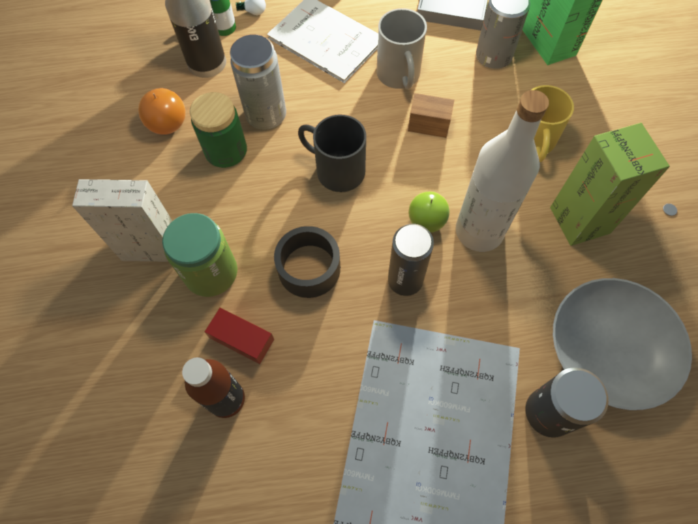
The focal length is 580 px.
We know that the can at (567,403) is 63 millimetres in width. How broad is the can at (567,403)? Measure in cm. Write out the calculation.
Actual size ~ 6.3 cm (given)
Answer: 6.3 cm
